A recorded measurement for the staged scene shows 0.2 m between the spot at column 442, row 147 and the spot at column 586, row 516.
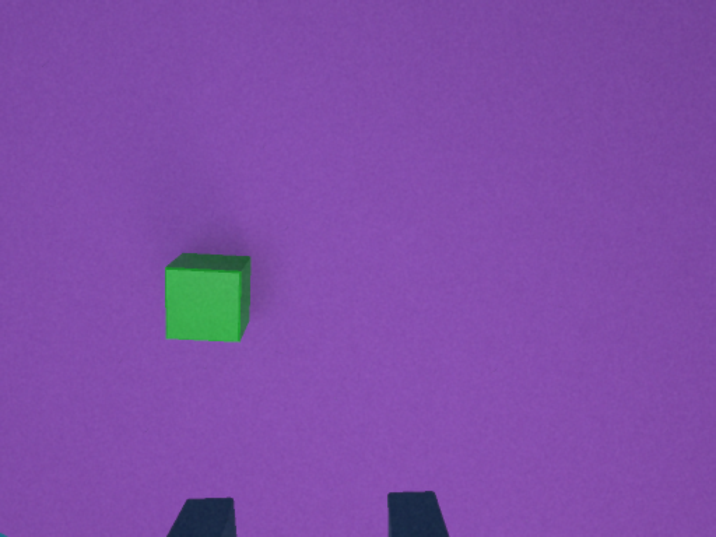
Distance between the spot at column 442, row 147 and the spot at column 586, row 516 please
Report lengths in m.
I get 0.2 m.
